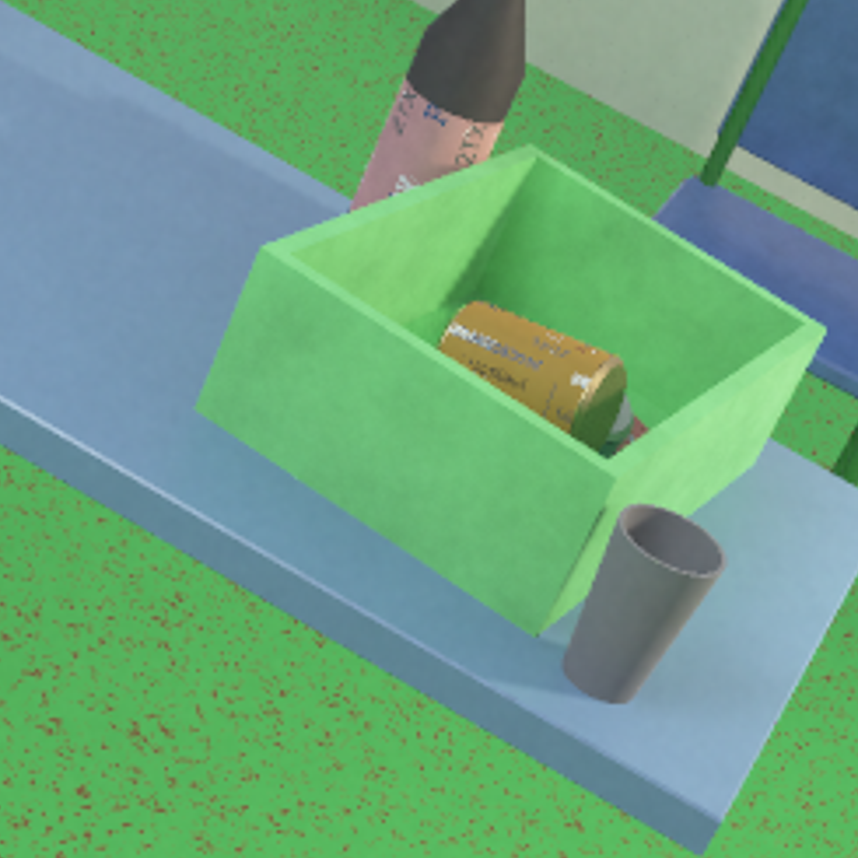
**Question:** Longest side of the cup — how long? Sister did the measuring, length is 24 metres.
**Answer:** That 24 metres doesn't fit this picture. I'd estimate 0.12 metres.

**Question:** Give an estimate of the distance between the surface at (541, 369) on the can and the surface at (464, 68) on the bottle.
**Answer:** ~0.26 metres

